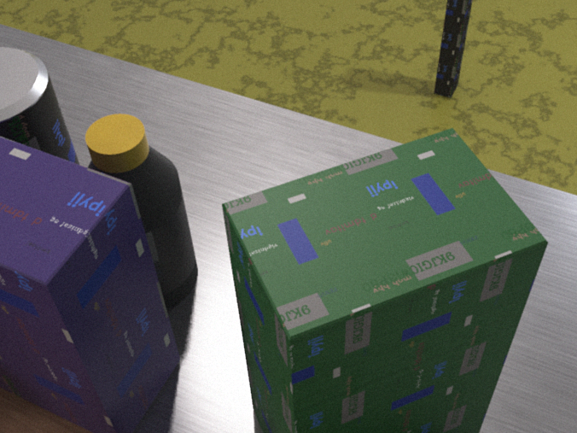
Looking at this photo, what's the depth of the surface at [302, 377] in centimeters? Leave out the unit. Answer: 27.1
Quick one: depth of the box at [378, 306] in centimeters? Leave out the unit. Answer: 25.7
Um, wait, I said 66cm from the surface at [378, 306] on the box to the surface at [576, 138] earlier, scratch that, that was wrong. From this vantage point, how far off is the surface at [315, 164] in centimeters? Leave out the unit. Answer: 53.8
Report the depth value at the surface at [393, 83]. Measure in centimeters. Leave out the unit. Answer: 199.6
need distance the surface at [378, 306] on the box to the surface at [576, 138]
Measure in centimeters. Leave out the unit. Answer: 172.7
